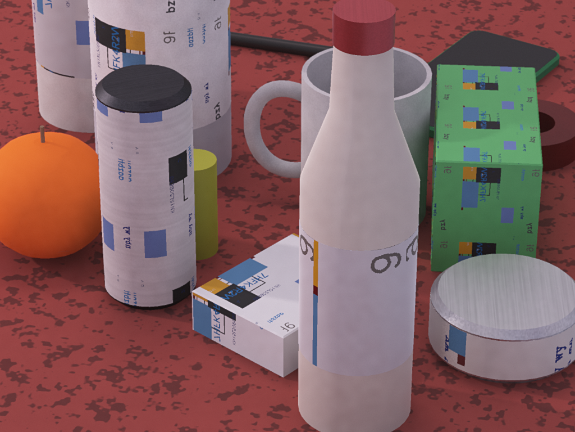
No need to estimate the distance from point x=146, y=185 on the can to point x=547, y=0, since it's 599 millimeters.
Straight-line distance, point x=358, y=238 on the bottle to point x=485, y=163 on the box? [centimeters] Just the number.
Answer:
21.6
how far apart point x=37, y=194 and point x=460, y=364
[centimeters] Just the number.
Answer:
30.5
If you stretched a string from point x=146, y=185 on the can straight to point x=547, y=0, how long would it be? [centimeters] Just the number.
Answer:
59.9
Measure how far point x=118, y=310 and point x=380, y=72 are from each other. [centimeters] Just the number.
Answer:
31.3
